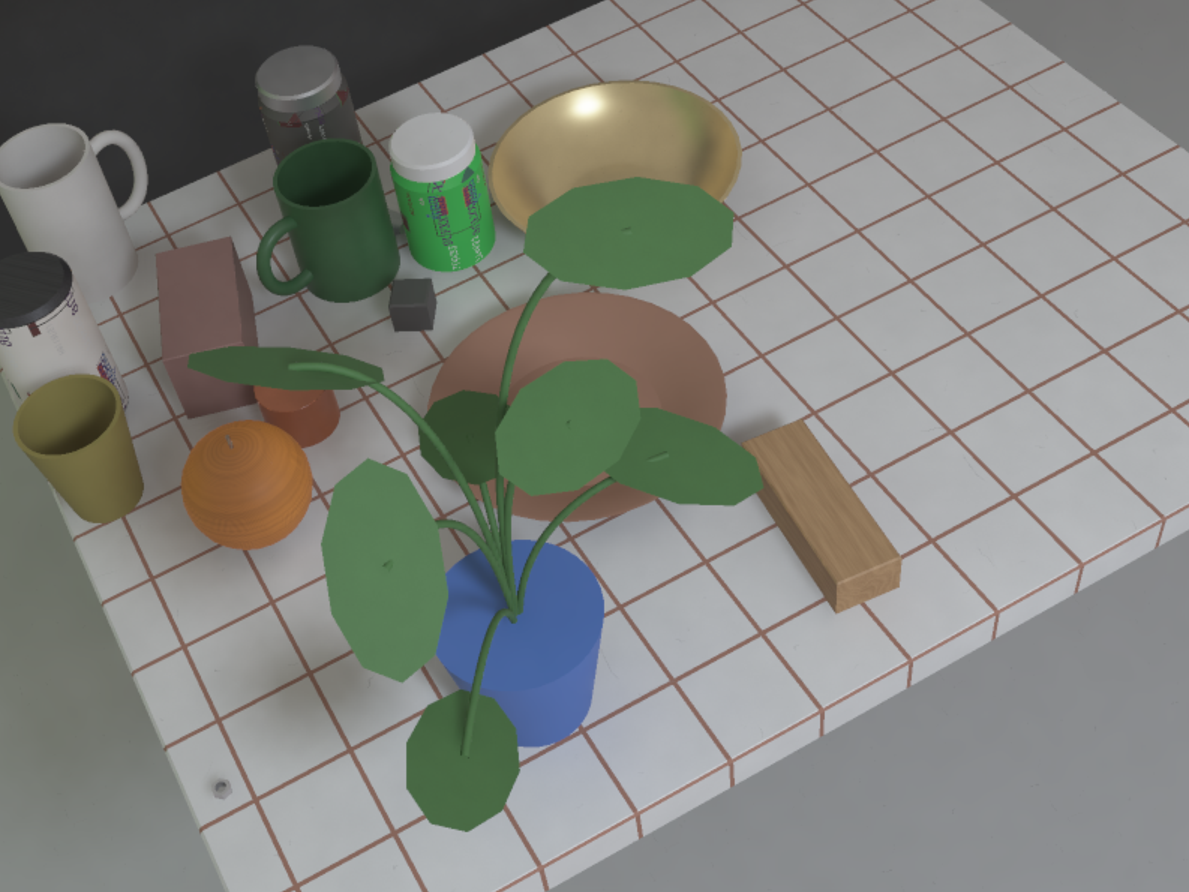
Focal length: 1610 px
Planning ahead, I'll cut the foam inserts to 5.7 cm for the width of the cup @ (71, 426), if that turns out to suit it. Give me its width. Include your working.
Distance ≈ 97.7 cm
Endpoints: (48, 480), (124, 415)
Apparent span = √((124 − 48)² + (480 − 415)²) = 100 px
Physical span = distance × apparent span ÷ focal length = 97.7 × 100 ÷ 1610 = 6.1 cm
